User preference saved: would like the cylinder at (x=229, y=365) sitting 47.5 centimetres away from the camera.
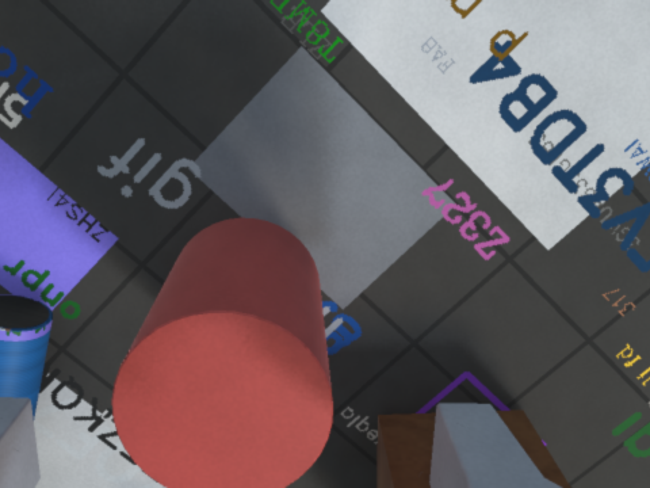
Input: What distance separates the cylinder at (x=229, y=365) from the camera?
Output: About 10.3 centimetres.
